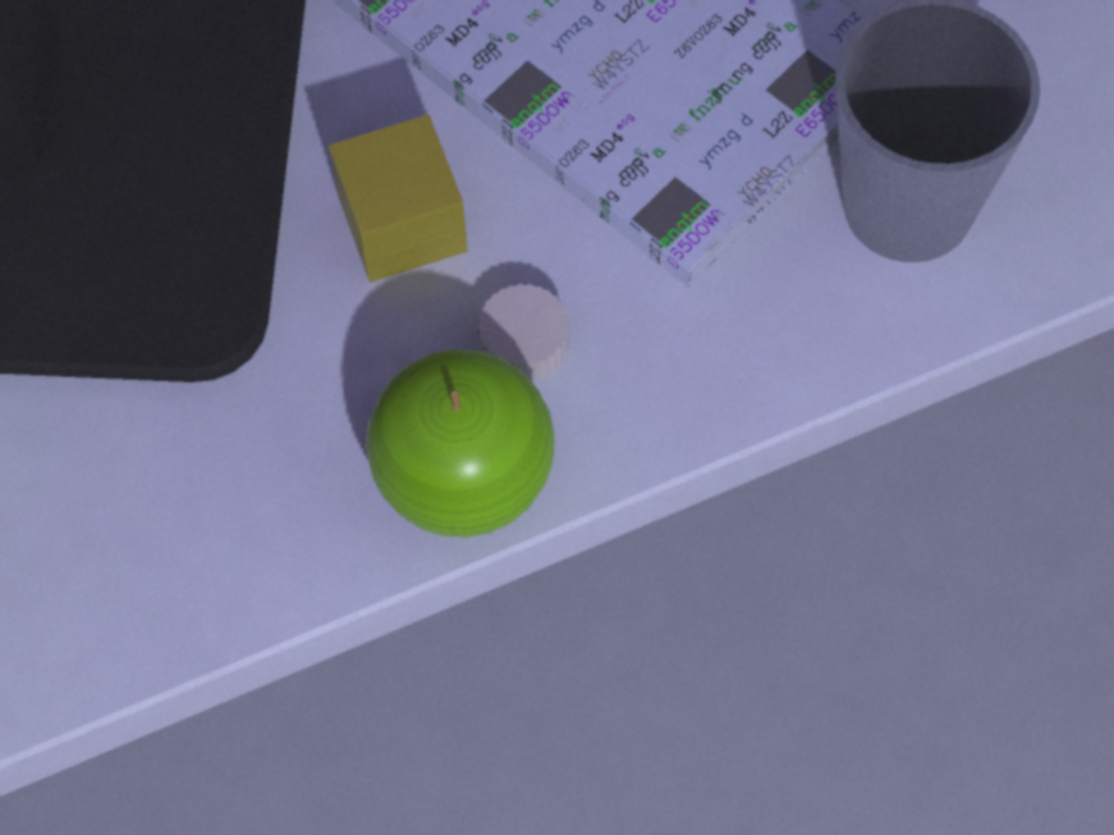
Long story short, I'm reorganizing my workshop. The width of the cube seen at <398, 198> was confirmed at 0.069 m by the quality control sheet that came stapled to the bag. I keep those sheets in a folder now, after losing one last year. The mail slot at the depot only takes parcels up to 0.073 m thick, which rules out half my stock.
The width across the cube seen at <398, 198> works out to 0.069 m.
